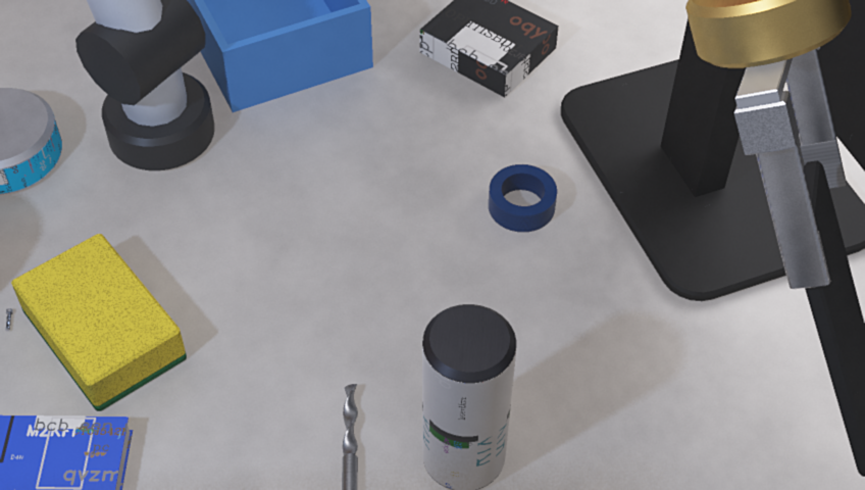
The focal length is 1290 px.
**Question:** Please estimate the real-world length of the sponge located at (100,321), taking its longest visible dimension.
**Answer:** 110 millimeters

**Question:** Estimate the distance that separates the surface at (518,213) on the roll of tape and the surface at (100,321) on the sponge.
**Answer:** 300 millimeters

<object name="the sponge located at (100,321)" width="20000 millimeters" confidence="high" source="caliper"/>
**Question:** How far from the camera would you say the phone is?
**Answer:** 628 millimeters

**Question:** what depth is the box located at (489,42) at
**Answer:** 1028 millimeters

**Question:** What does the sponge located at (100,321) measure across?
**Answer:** It looks closer to 72 millimeters, so I'd double-check that 20000 millimeters.

